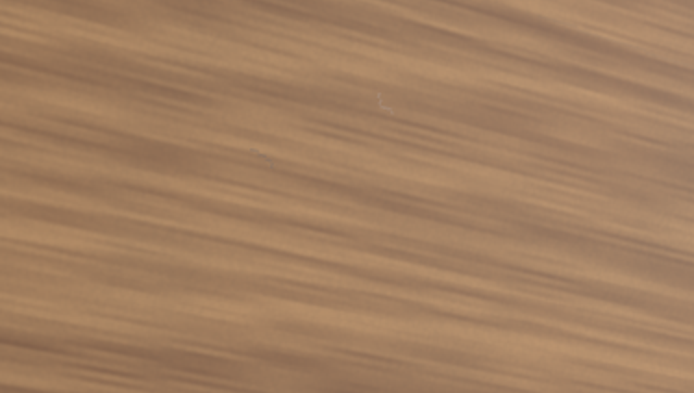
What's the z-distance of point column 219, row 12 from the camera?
18.1 centimeters.

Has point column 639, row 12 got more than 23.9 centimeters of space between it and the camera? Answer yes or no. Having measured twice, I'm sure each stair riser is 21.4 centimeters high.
No.

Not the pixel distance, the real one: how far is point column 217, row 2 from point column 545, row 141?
5.1 centimeters.

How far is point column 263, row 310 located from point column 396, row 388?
2.2 centimeters.

